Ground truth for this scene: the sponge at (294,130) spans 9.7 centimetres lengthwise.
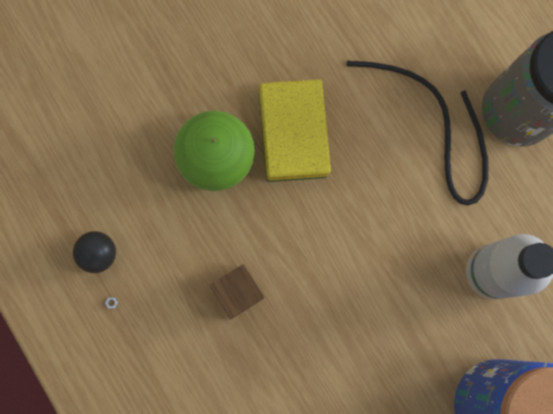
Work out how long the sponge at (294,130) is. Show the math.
True size ≈ 9.7 cm (given)
So the length is 9.7 cm.
